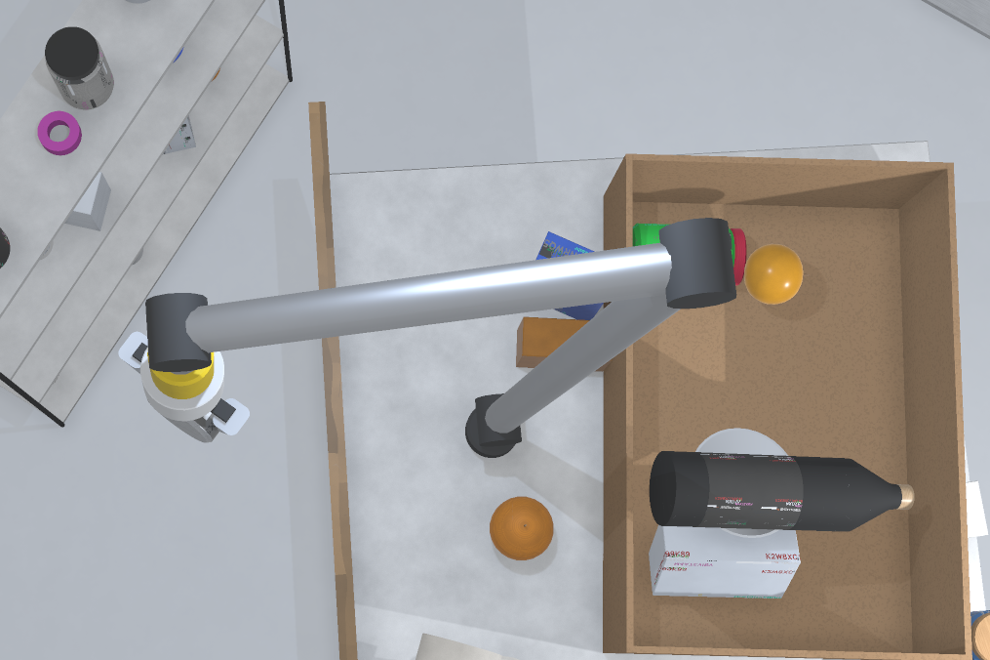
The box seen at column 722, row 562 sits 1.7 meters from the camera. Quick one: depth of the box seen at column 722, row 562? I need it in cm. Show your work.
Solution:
Distance from the camera: about 170.0 cm (from the question)
So the depth is 170.0 cm.
